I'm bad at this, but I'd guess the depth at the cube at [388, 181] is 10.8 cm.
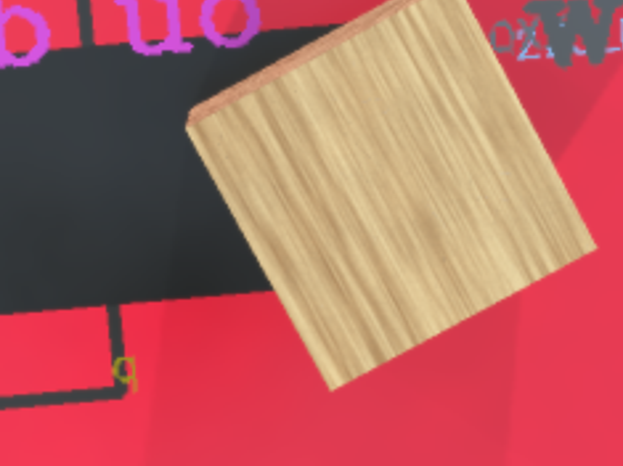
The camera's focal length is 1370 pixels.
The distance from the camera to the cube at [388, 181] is 23.1 cm.
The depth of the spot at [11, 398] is 28.4 cm.
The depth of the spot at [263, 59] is 27.7 cm.
